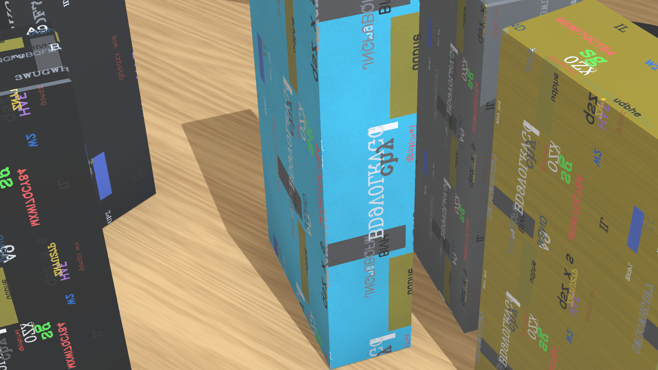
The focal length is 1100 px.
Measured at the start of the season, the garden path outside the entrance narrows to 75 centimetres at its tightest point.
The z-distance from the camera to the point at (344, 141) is 40 centimetres.
